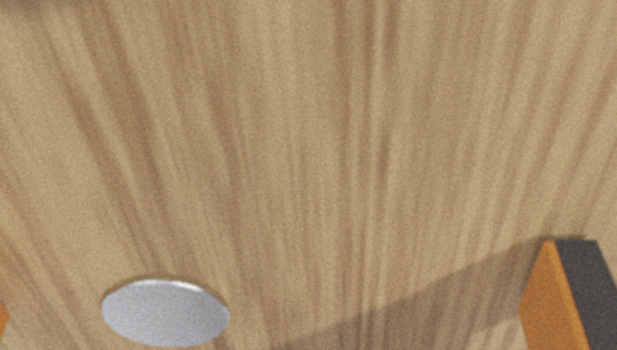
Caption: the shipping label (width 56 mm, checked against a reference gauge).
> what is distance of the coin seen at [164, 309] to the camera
127 mm
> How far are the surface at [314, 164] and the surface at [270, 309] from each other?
44 mm
